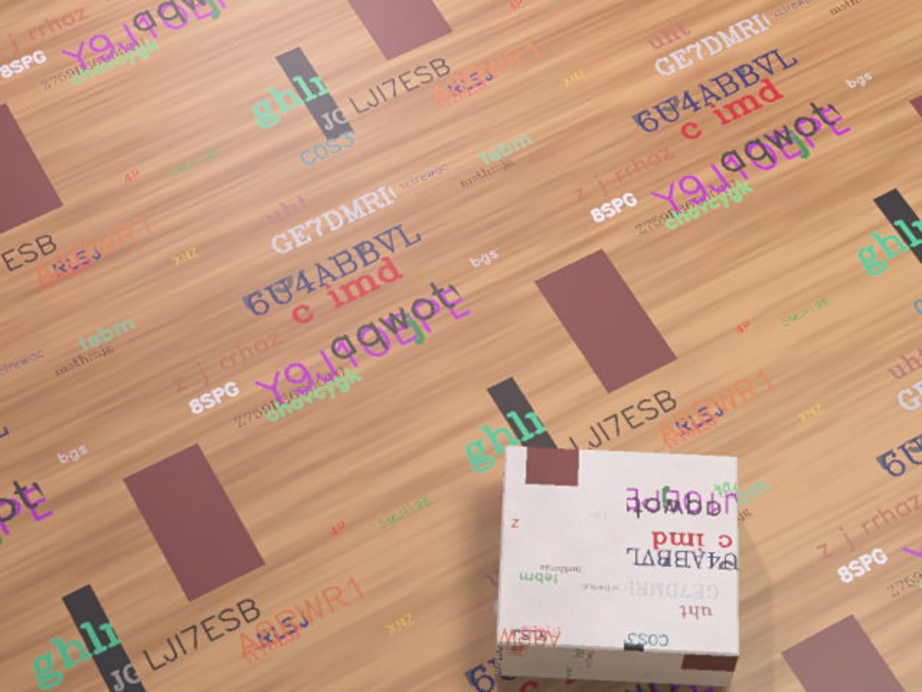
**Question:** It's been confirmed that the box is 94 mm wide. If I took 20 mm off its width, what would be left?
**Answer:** 74 mm

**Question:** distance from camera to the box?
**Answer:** 948 mm

